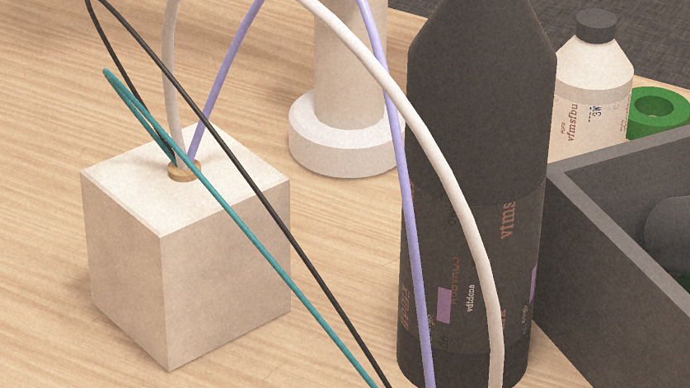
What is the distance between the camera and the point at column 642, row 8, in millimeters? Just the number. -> 2945
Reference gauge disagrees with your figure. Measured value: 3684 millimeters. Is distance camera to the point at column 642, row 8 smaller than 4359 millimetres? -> yep
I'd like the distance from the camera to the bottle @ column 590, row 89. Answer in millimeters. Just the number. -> 1475
